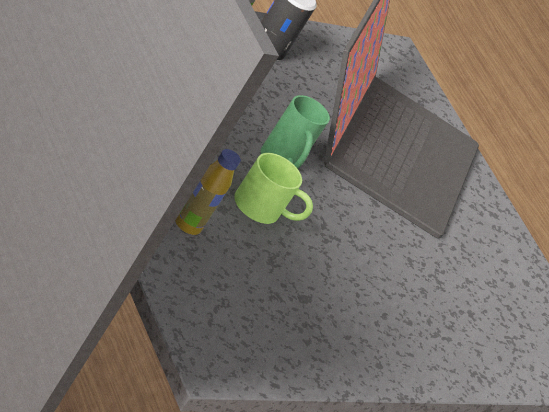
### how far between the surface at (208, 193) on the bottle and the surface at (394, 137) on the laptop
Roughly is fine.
About 0.6 metres apart.

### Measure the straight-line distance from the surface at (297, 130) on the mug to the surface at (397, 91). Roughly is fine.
The distance is about 0.4 metres.

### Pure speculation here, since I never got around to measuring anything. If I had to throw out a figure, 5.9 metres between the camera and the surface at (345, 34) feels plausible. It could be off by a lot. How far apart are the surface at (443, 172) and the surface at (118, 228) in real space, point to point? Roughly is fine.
Around 1.1 metres.

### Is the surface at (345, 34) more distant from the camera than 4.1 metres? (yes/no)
no

